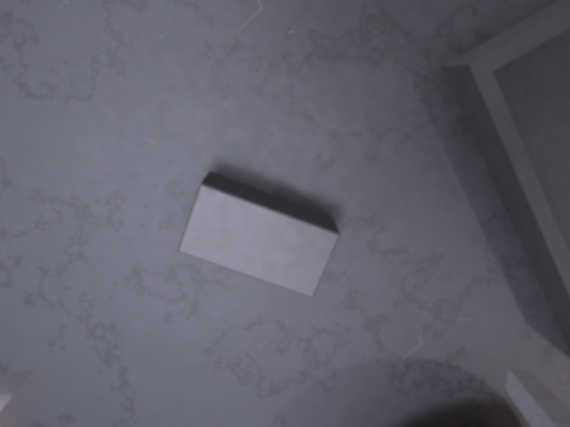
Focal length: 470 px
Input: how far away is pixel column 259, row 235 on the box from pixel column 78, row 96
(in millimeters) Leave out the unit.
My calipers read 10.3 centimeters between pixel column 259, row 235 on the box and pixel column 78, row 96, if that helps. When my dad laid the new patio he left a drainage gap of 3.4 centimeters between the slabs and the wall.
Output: 103
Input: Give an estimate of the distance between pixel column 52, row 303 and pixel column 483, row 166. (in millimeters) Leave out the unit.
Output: 223
